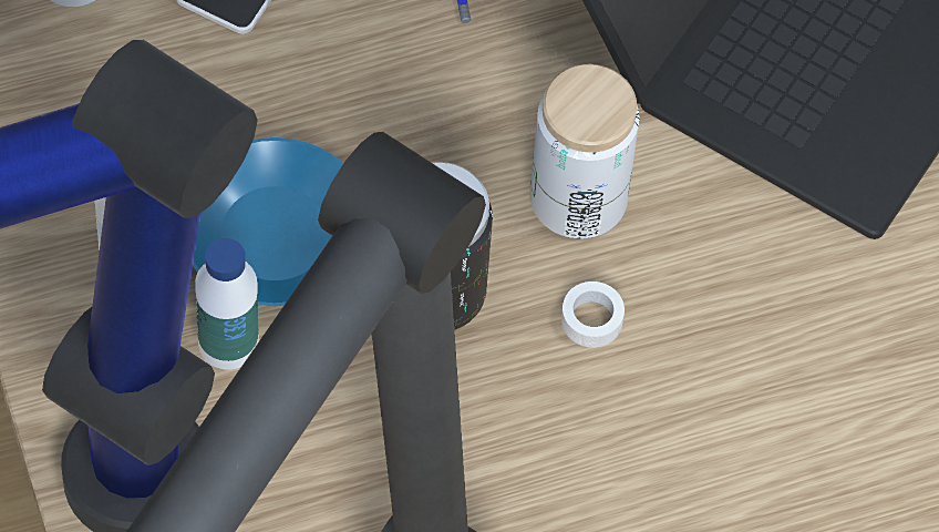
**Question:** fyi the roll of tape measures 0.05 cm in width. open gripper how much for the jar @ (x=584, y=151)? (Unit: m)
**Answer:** 0.08 m

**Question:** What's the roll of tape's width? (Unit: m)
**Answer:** Roughly 0.05 m. The 0.05 cm figure must have the wrong number or unit.

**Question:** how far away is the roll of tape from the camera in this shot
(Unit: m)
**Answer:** 3.22 m

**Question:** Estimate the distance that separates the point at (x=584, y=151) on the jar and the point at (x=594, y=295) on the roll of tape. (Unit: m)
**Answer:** 0.14 m

